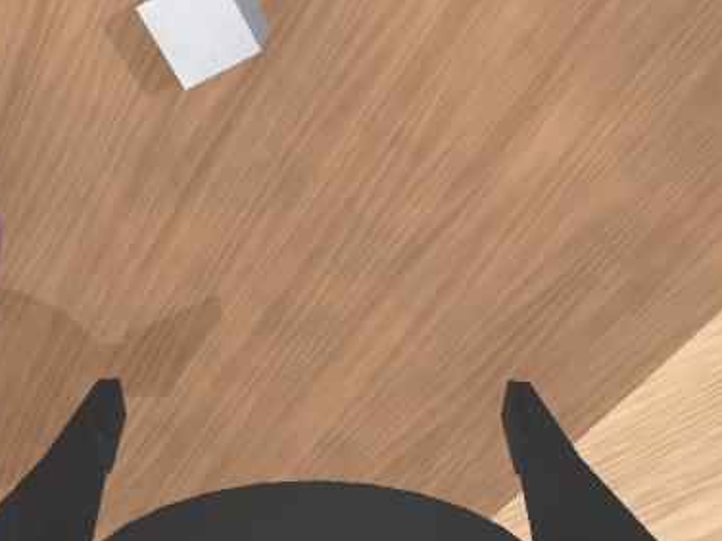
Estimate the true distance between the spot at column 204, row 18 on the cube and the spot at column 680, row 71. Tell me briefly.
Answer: 5.3 inches
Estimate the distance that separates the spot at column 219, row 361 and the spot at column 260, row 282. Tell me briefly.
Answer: ~1.5 inches
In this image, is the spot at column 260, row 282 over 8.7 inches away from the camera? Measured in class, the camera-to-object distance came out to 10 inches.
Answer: yes
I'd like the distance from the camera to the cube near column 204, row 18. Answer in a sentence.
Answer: The camera is 7.5 inches from the cube near column 204, row 18.
